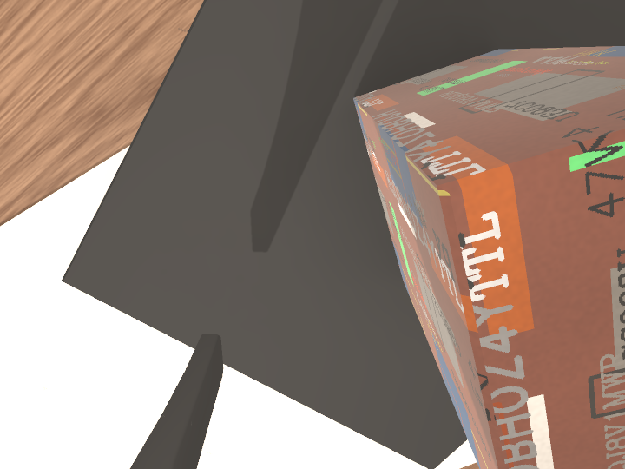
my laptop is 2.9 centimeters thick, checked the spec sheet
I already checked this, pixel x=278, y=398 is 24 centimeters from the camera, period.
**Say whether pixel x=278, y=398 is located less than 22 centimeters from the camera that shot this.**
No.

